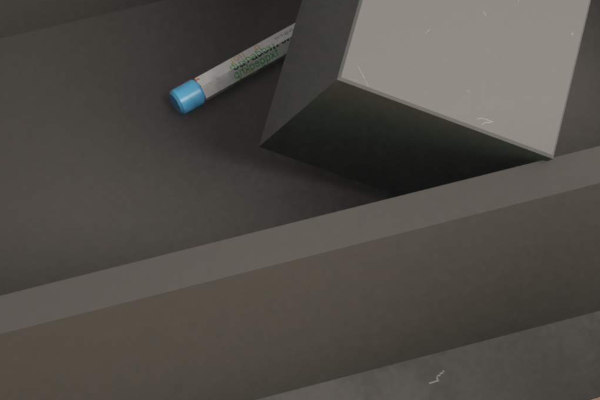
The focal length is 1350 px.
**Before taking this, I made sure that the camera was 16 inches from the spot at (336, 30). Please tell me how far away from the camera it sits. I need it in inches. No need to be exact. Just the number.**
16

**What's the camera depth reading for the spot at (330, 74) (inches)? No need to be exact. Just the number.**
16

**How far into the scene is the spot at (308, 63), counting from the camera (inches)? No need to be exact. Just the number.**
17

